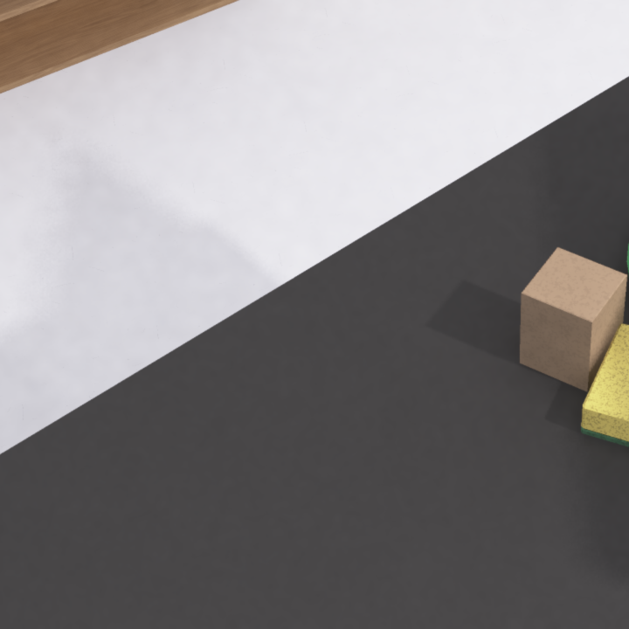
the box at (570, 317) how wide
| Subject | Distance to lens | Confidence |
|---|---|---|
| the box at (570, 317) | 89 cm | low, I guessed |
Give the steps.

Distance from the camera ~ 136.0 cm
Edge pixels: (521, 296), (613, 336)
Size in pixels = sqrt((613 - 521)**2 + (336 - 296)**2) = 100 px
Focal length ~ 1640 px
True size = distance from the camera * size in pixels / focal length = 136.0 * 100 / 1640 = 8.3 cm
